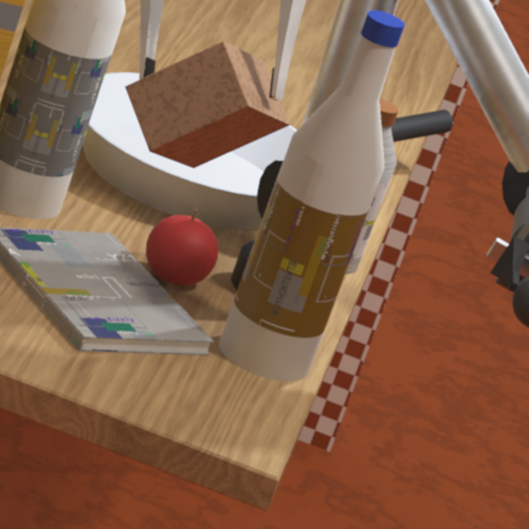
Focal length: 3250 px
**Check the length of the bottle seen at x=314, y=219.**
0.31 m

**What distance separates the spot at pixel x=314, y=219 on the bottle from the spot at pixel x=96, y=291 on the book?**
0.19 m

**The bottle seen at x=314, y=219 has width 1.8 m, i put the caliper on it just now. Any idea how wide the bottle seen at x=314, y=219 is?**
1.8 m can't be right. It looks like about 0.08 m.

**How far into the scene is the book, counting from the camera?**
2.59 m

